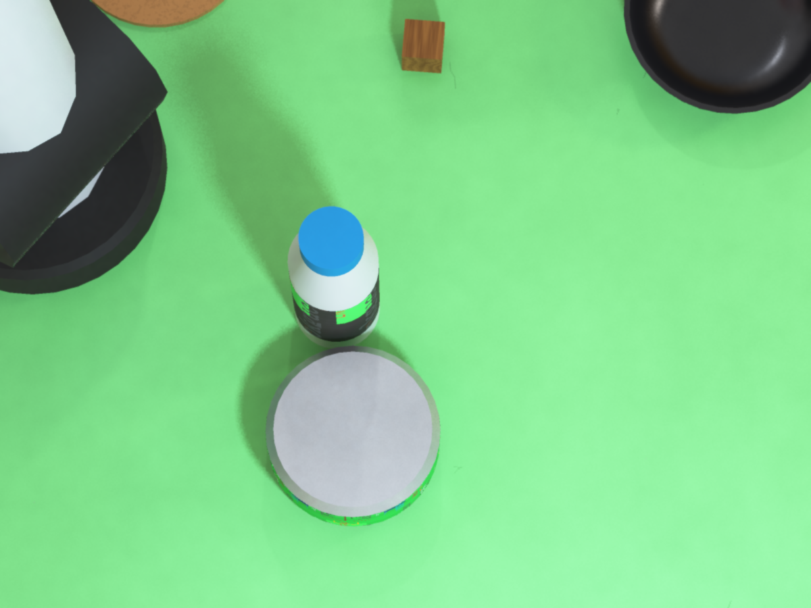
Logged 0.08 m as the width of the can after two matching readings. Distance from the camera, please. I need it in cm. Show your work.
Real size = 8.0 cm, as given
Edge pixels: (265, 436), (439, 436)
Size in pixels = 439 - 265 = 174 px
Focal length ≈ 2600 px
Depth = focal length · real size / size in pixels = 2600 · 8.0 / 174 = 119.5 cm
